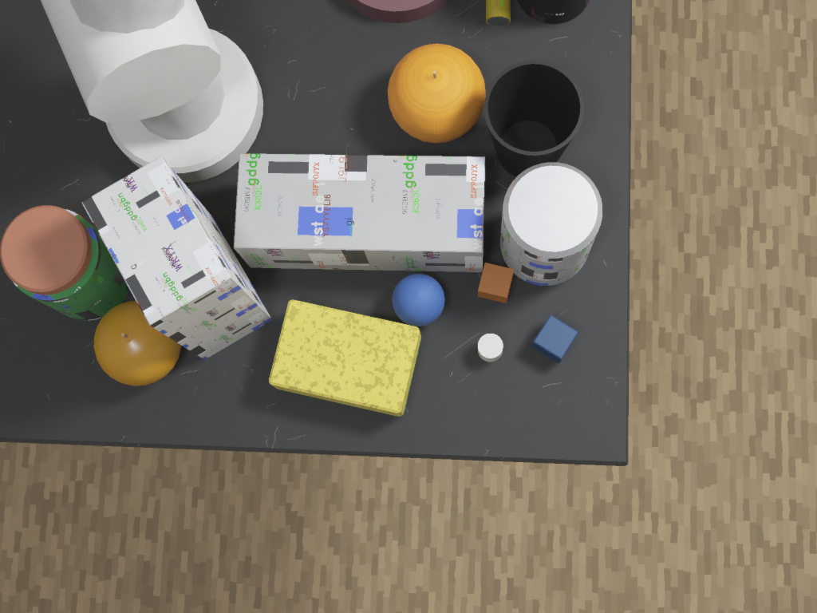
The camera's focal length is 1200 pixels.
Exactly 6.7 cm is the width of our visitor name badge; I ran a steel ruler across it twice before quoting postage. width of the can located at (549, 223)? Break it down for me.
Depth ≈ 88.7 cm
Edge pixels: (503, 205), (593, 241)
Size in the image = √((593 − 503)² + (241 − 205)²) = 97 px
Physical size = depth × size in the image / focal length = 88.7 × 97 / 1200 = 7.2 cm
